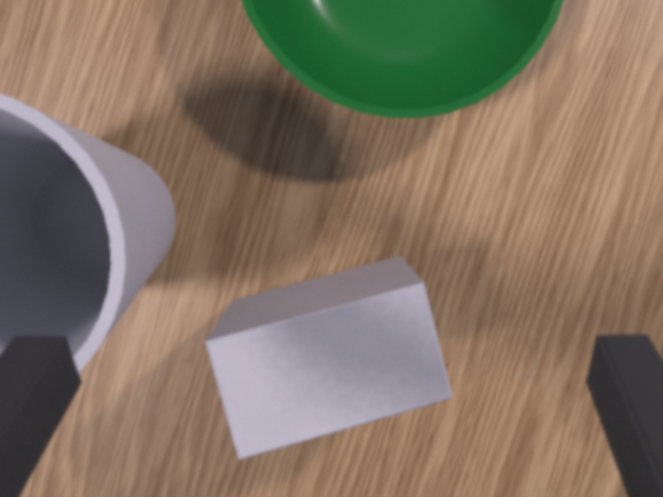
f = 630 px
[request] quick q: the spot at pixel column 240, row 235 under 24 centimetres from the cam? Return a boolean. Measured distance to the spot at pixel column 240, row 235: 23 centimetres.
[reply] True.
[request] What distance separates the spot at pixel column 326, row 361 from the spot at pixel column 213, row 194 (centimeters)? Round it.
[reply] 8
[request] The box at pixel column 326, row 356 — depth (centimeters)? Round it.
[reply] 18
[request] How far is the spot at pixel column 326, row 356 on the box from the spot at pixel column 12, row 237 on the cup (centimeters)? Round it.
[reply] 11
